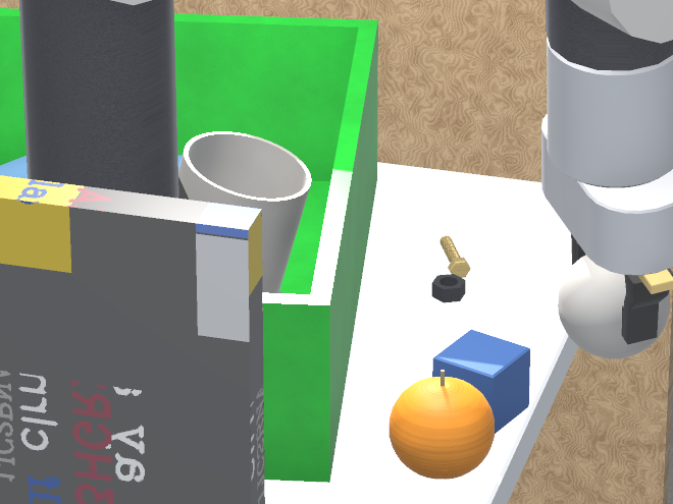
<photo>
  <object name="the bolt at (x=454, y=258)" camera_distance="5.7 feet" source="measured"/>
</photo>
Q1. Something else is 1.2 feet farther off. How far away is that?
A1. 6.9 feet

